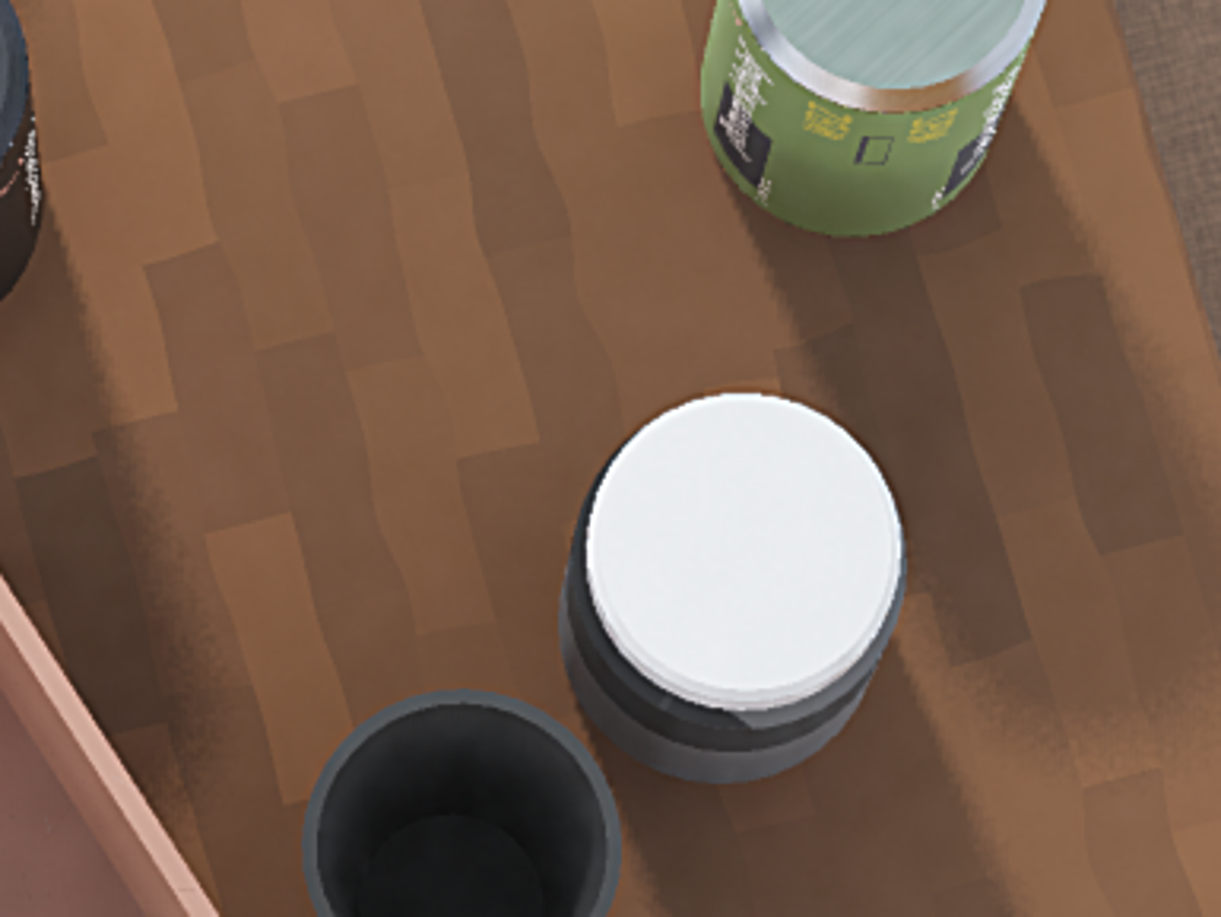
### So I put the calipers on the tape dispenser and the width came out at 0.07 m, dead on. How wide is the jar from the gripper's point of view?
0.07 m

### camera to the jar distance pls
1.57 m

